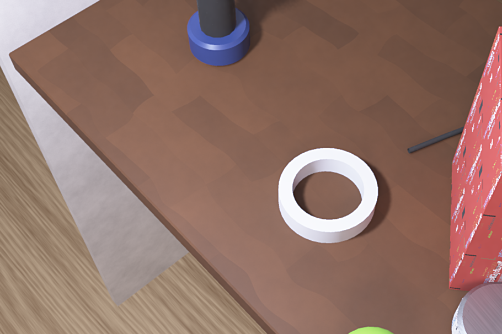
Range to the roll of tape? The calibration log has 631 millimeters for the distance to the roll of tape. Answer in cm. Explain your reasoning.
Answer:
Depth = 63.1 cm (your figure)
No estimate is needed, so the answer is 63.1 cm.
